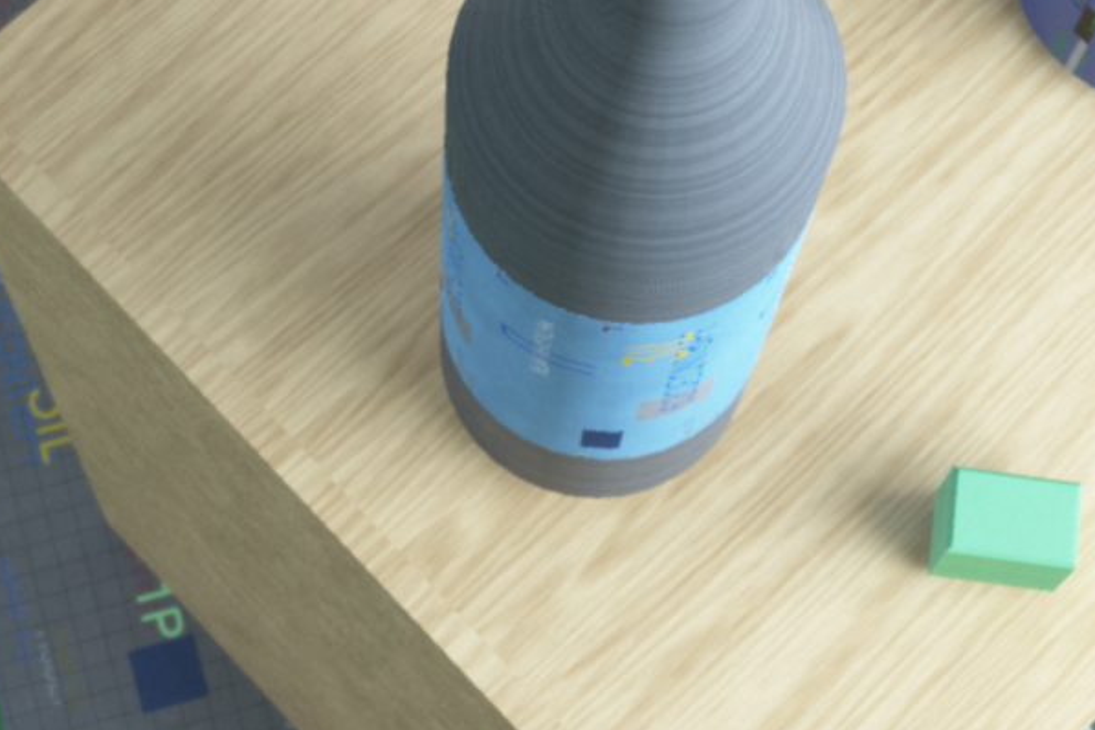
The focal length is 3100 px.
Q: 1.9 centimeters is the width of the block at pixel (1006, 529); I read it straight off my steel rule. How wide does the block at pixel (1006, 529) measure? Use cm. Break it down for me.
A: Real size ≈ 1.9 cm (from the question)
So the width is 1.9 cm.
